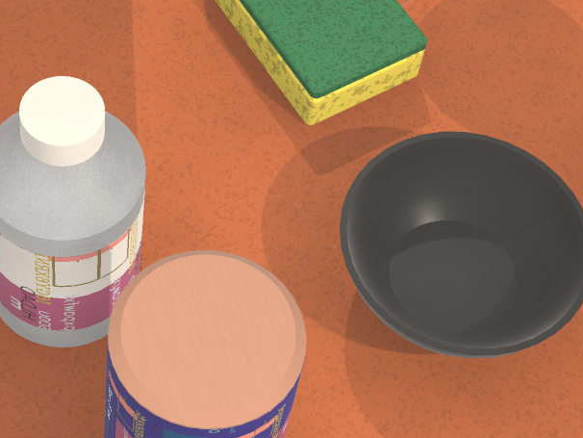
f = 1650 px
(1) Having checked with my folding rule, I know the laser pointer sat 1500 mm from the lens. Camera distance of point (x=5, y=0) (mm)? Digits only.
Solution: 759
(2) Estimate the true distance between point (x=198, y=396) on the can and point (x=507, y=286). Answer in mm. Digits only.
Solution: 212
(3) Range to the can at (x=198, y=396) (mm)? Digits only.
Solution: 534
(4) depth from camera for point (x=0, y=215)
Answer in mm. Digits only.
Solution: 600
